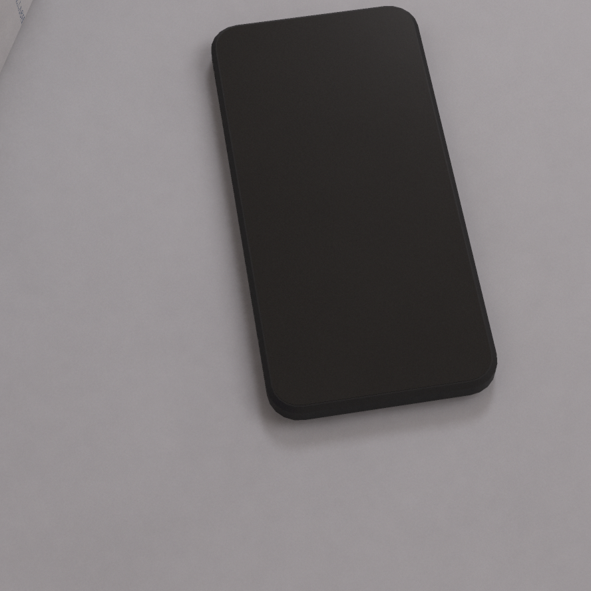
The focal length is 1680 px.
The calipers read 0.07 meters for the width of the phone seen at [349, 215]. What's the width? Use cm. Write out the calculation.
Physical size ≈ 7.0 cm (from the question)
No estimate is needed, so the answer is 7.0 cm.
